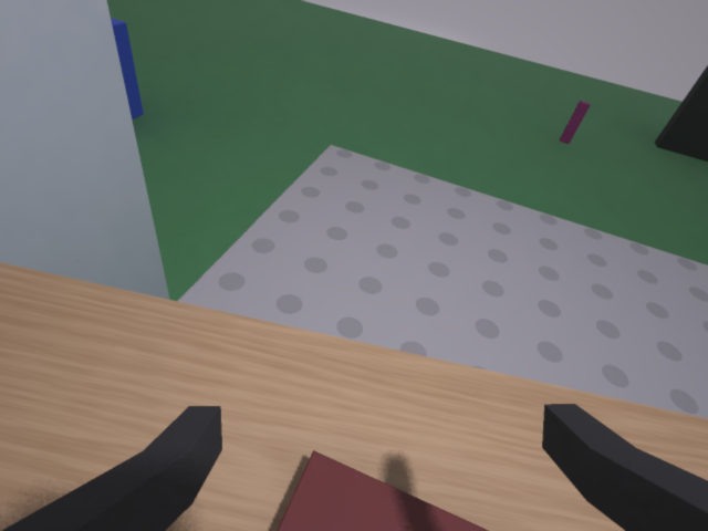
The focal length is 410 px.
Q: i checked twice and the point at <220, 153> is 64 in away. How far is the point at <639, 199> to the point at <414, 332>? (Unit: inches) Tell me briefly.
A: It comes to 82.6 in.
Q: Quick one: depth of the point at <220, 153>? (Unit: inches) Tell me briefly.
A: The depth is 64 in.
